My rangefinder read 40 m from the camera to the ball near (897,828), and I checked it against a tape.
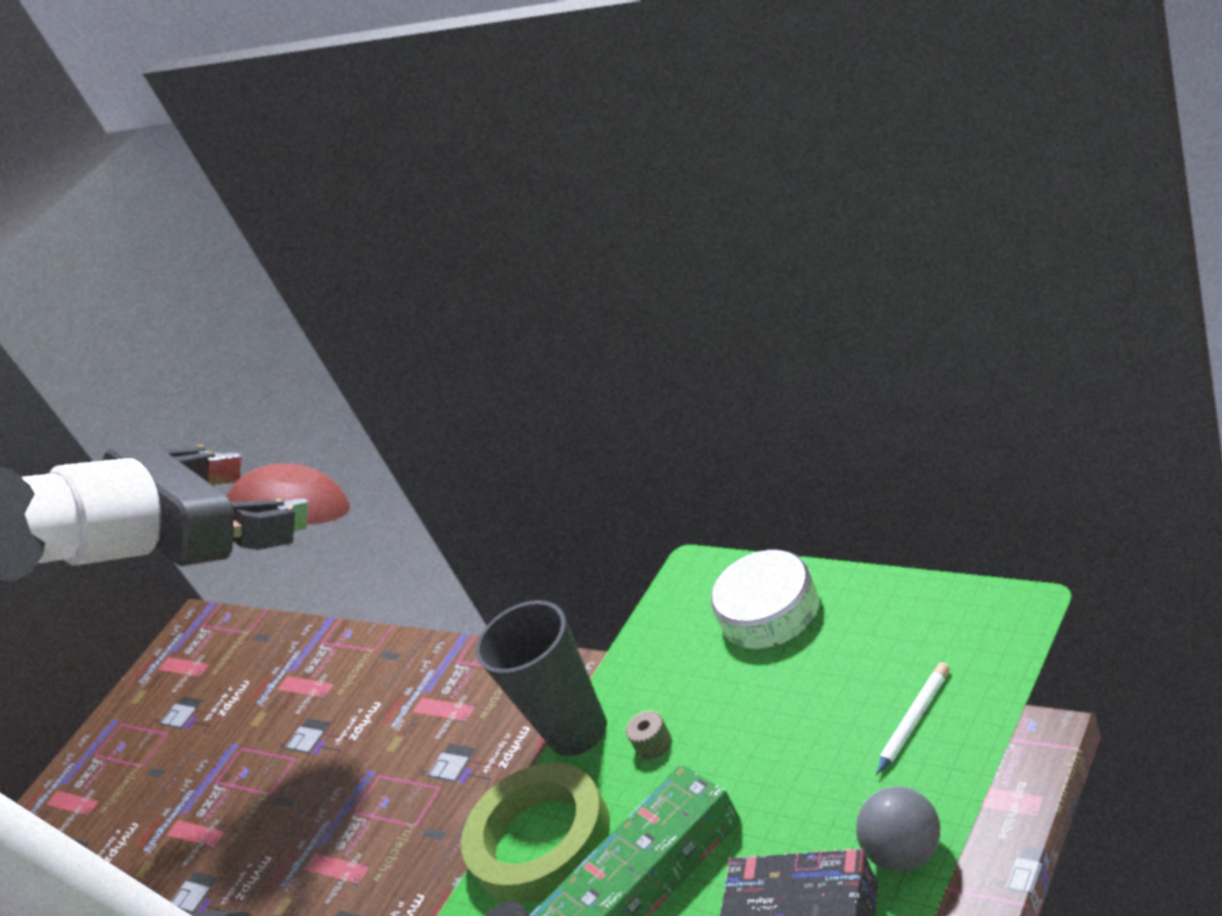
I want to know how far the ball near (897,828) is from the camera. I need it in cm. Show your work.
40 m can't be right, so I'll go by the picture.
Real span ≈ 5.5 cm
Edges: (867, 798), (928, 859)
Apparent span = sqrt((928 - 867)^2 + (859 - 798)^2) = 86 px
Focal length ≈ 1480 px
Depth = focal length * real span / apparent span = 1480 * 5.5 / 86 = 94.7 cm
